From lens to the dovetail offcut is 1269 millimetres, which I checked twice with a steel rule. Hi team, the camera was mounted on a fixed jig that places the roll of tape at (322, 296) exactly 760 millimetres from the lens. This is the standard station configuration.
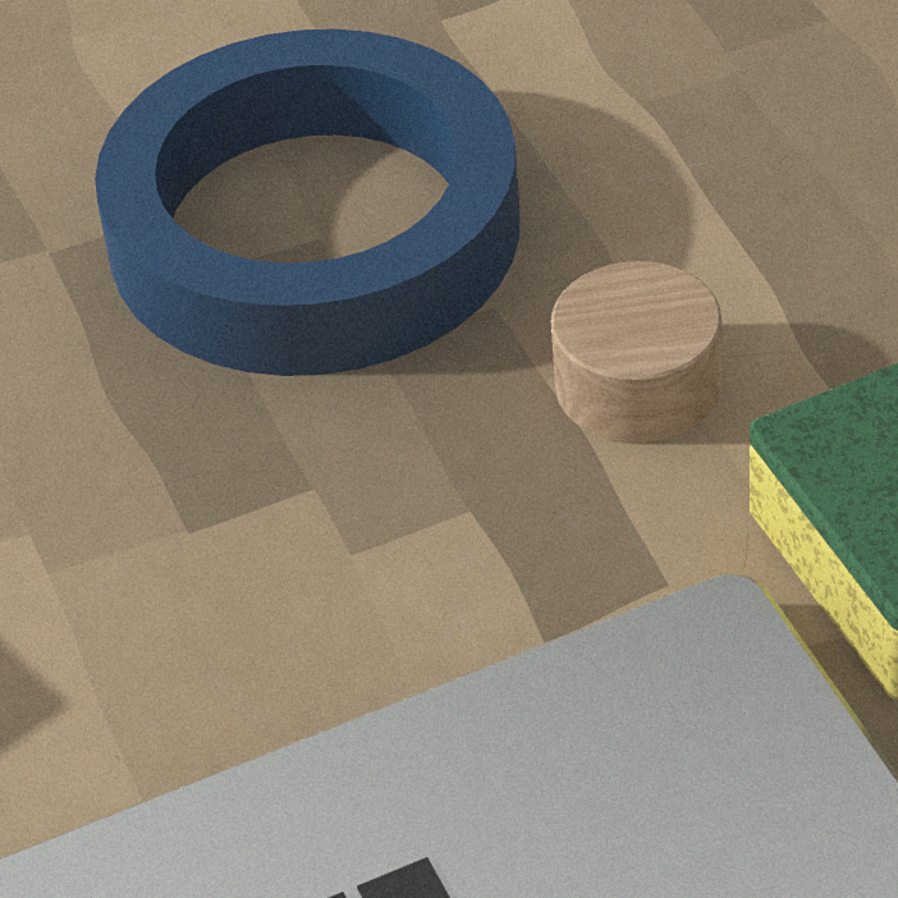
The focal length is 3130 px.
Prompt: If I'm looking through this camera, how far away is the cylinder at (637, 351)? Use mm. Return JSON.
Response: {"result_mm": 746}

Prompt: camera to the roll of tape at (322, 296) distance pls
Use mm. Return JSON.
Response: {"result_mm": 760}

